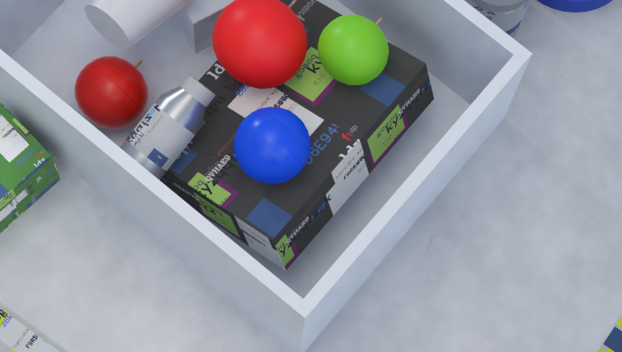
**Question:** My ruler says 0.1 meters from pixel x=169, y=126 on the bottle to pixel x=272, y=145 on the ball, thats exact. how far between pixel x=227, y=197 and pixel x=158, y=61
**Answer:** It comes to 0.2 meters.

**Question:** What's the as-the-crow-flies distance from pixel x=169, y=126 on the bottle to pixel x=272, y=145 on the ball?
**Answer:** Straight line: 0.1 meters.

